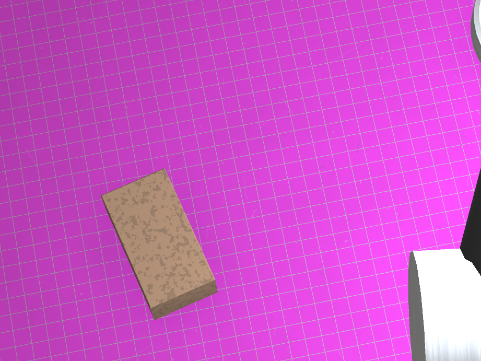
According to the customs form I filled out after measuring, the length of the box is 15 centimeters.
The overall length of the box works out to 15 centimeters.
